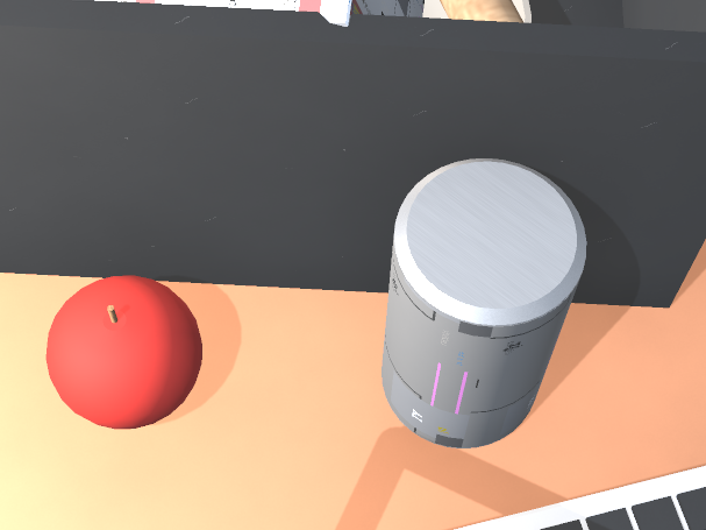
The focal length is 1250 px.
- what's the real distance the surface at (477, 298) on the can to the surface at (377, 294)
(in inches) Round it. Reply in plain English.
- Straight-line distance, the surface at (477, 298) on the can to the surface at (377, 294): 6 inches.
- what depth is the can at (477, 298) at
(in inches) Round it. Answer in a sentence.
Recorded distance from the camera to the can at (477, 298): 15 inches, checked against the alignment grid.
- The range from the camera to the can at (477, 298) is 15 inches.
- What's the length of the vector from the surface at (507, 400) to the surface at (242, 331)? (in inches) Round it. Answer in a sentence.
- A straight line from the surface at (507, 400) to the surface at (242, 331) would be 5 inches long.
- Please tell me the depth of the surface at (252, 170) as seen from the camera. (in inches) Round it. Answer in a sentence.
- The surface at (252, 170) is at a depth of 17 inches.
